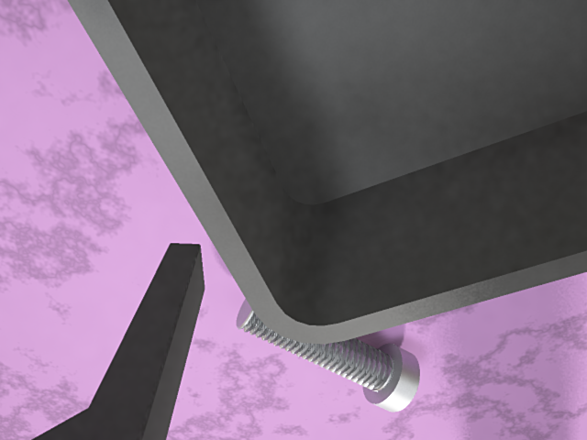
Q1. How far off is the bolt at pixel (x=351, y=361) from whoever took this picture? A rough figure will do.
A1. 8 inches

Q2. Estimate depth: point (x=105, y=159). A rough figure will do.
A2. 7 inches

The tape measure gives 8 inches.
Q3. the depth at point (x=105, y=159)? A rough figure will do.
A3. 8 inches

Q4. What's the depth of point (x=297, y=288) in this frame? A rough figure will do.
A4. 6 inches

